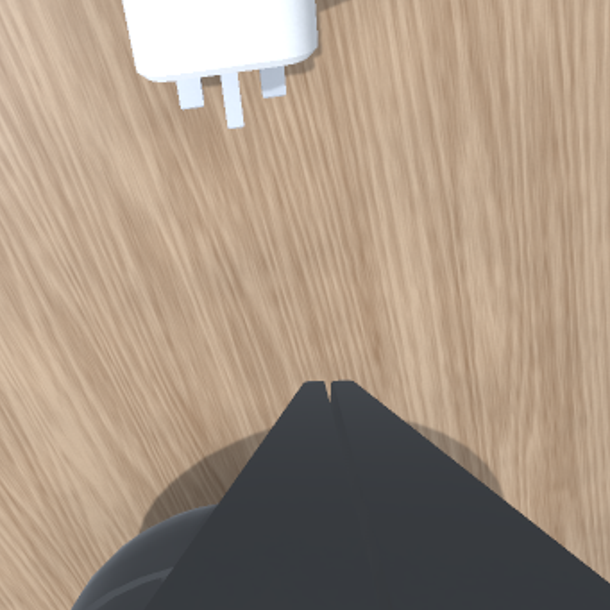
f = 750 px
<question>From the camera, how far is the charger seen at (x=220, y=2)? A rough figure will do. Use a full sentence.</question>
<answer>The range from the camera to the charger seen at (x=220, y=2) is 6 inches.</answer>
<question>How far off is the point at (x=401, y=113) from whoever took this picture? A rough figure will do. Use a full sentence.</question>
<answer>The point at (x=401, y=113) is at a depth of 9 inches.</answer>
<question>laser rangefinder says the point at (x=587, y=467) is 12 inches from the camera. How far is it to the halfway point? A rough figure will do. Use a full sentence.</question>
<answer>It works out to 6 inches.</answer>
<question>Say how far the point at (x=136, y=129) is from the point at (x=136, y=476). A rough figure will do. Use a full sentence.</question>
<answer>The point at (x=136, y=129) and the point at (x=136, y=476) are 5 inches apart.</answer>
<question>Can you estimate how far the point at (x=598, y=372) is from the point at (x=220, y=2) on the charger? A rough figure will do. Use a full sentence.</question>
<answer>The direct distance between the point at (x=220, y=2) on the charger and the point at (x=598, y=372) works out to 8 inches.</answer>
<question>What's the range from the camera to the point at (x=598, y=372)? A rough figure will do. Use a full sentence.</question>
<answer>Along the camera's viewing axis, the point at (x=598, y=372) is 11 inches out.</answer>
